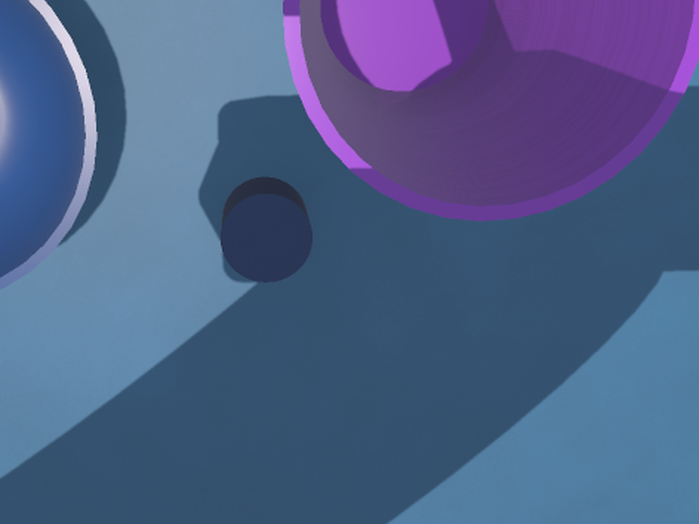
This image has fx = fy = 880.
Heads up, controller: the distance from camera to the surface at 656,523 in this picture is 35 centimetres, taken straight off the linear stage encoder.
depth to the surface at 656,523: 35 centimetres.
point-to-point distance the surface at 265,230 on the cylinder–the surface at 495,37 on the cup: 9 centimetres.
